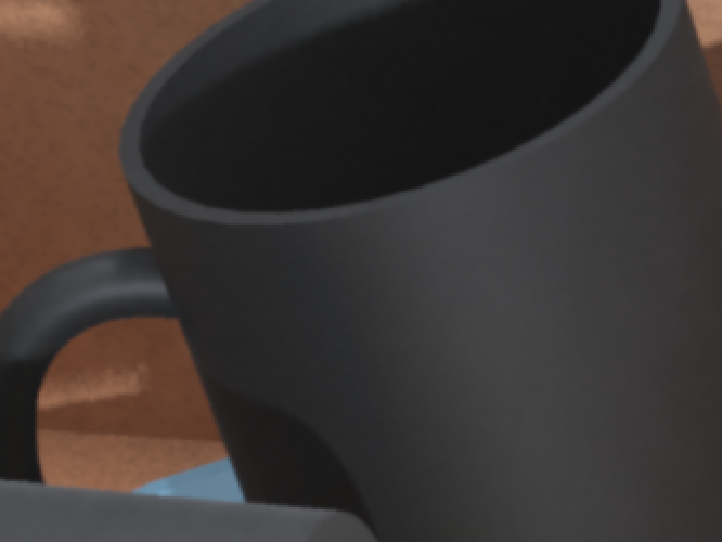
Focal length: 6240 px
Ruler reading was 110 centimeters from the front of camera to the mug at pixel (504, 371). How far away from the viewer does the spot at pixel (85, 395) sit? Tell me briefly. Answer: The camera is 142.2 centimeters from the spot at pixel (85, 395).
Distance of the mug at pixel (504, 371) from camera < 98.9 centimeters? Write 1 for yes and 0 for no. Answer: 0
